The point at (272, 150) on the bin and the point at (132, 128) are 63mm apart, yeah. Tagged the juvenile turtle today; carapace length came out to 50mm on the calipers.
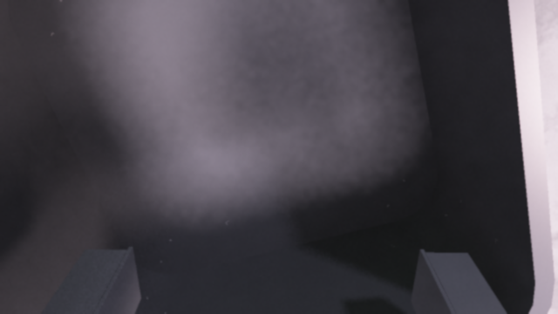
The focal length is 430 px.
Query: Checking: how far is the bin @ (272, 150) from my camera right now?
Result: ~192mm.
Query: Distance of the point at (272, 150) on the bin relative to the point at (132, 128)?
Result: 63mm.
